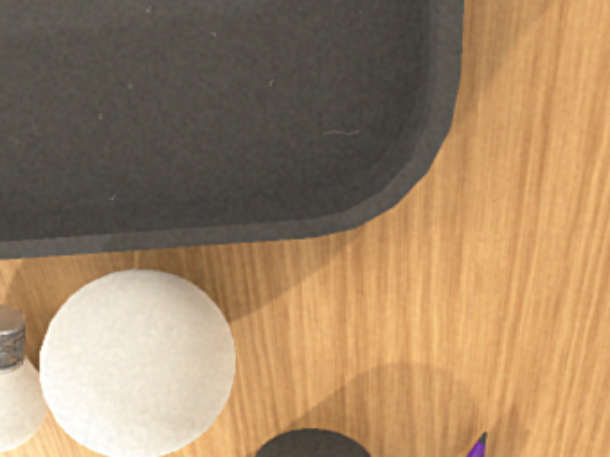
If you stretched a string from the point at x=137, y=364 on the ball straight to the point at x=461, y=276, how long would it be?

10.4 centimeters.

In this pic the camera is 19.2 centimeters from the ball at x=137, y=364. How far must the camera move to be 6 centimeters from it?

13.2 centimeters.

